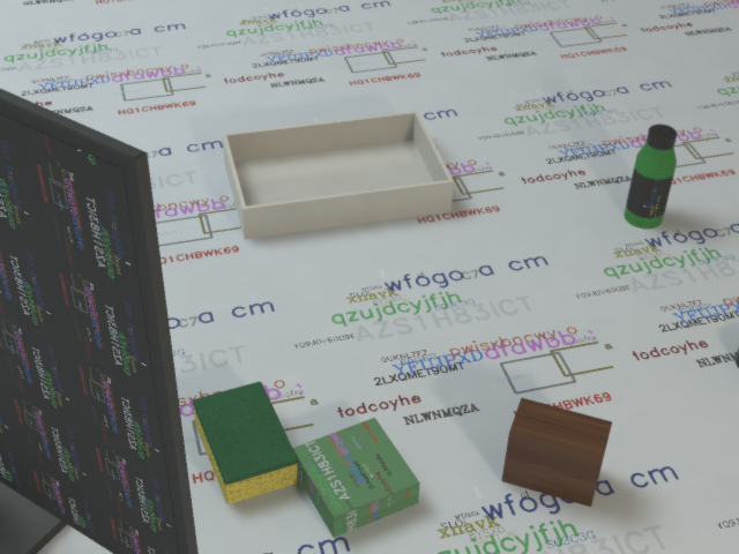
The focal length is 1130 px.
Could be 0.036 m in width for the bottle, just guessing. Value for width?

Maybe 0.041 m.

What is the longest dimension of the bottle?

Around 0.12 m, longest side.

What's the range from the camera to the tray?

The camera is 1.312 m from the tray.

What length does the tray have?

Somewhere around 0.24 m.

